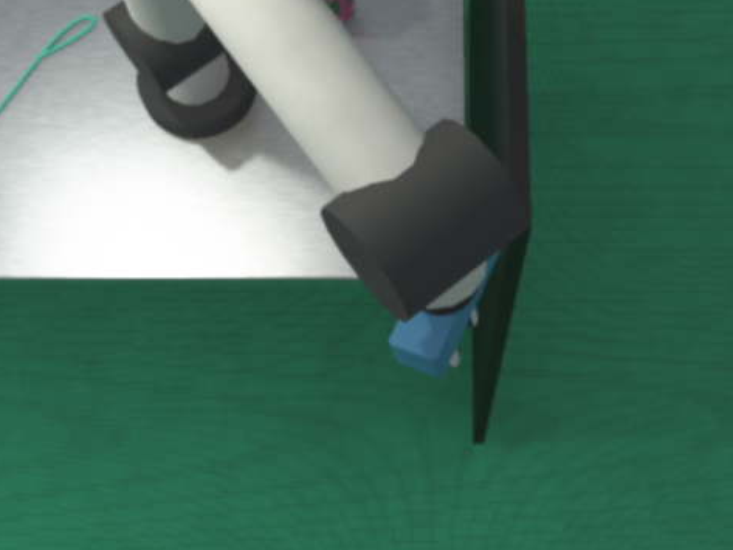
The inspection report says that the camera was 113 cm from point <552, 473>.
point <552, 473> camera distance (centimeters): 113
